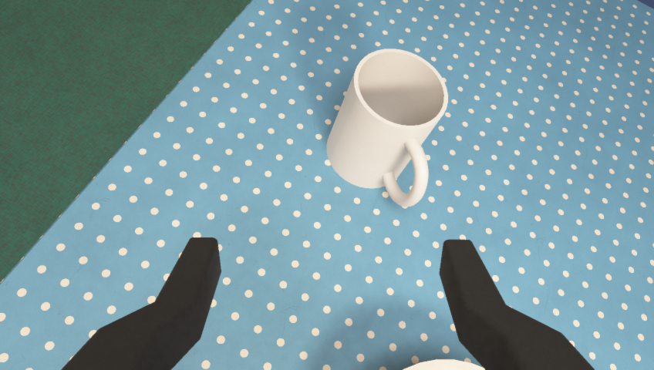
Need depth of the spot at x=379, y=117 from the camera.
~34.4cm.
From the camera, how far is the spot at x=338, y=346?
~36.3cm.
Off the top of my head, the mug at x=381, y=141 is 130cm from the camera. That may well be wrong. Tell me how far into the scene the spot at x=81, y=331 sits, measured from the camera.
~33.2cm.
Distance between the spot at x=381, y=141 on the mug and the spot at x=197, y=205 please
~14.7cm.
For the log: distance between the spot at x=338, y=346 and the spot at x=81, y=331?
~17.3cm.
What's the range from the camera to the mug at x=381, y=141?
~36.2cm.
